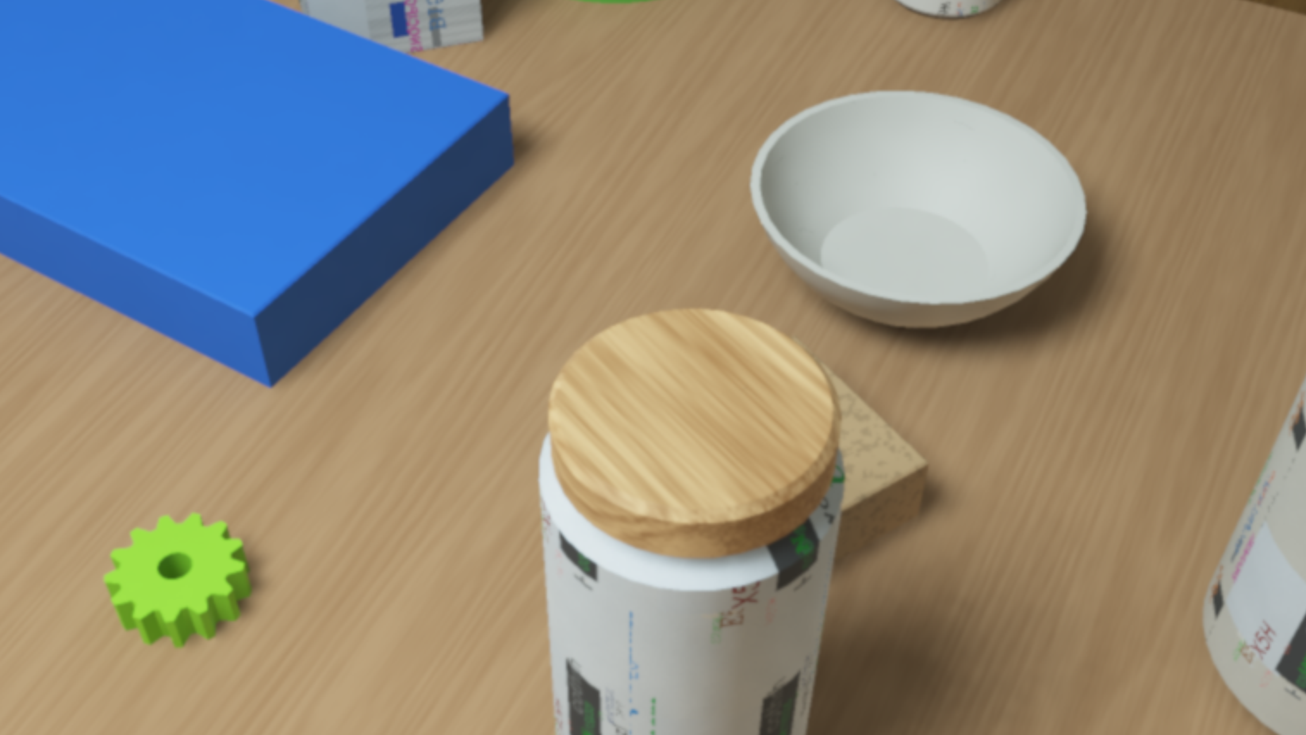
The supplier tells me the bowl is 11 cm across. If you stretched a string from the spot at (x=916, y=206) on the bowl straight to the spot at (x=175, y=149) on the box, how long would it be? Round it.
26 cm
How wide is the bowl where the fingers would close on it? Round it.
11 cm
